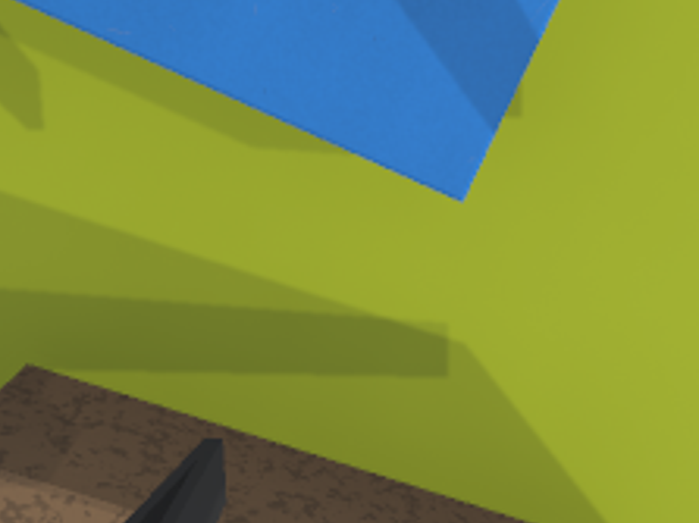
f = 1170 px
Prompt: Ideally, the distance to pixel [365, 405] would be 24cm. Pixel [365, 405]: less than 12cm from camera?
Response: nope

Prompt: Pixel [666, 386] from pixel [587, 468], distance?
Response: The distance from pixel [666, 386] to pixel [587, 468] is 2cm.

